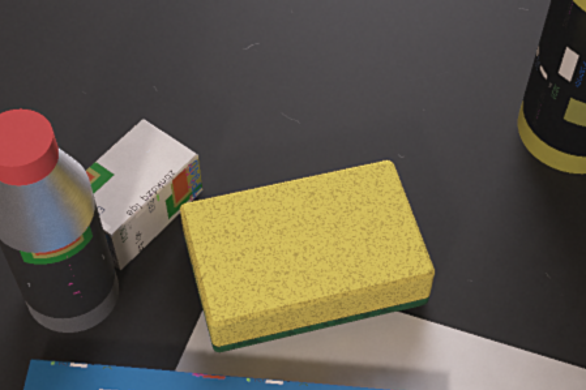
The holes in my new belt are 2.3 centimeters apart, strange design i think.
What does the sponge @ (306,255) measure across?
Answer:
Around 7.8 centimeters across.
